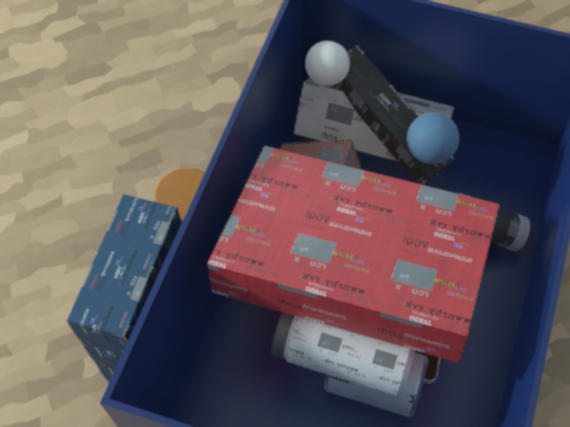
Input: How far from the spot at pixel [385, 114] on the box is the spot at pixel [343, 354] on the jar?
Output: 34.6 centimetres
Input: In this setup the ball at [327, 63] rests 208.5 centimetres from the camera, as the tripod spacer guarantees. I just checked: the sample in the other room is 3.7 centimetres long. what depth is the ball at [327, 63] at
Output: 208.5 centimetres
